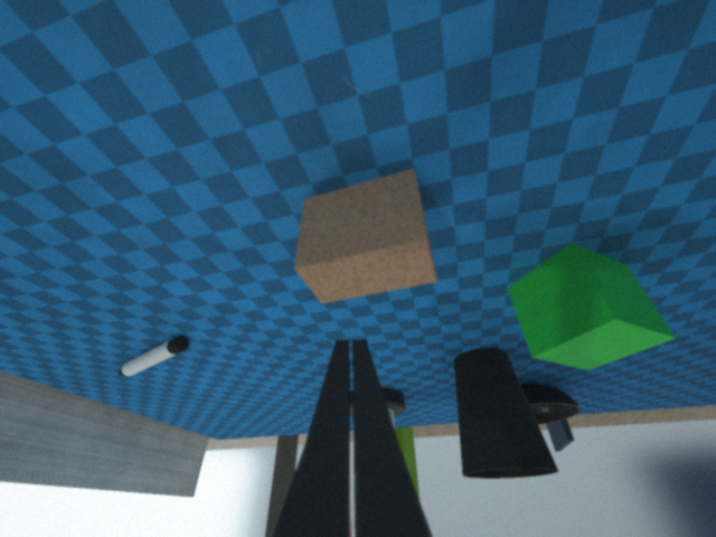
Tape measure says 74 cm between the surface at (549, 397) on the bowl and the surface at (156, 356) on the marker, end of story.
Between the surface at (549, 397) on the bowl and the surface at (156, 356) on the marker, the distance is 74 cm.
